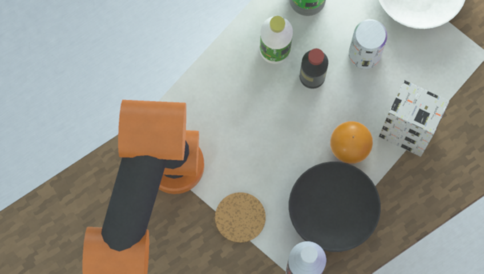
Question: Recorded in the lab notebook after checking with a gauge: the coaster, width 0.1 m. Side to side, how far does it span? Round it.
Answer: 0.1 m

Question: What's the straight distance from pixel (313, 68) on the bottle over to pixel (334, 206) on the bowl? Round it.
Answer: 0.3 m

